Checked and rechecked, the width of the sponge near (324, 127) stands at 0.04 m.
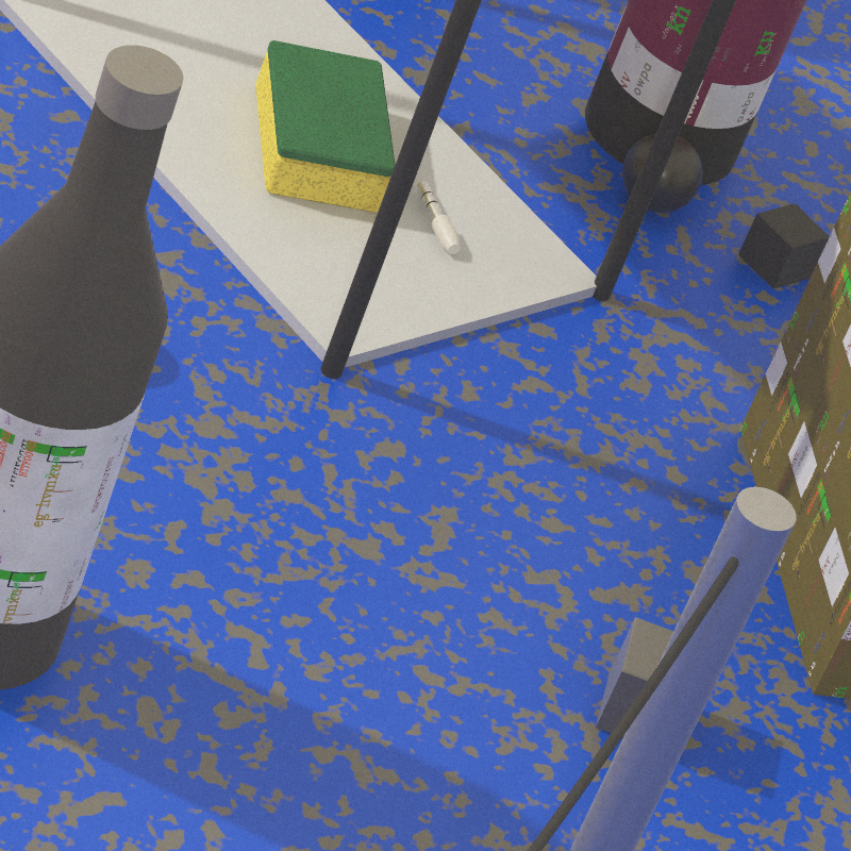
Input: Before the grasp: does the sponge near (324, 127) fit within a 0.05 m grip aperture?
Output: Yes.
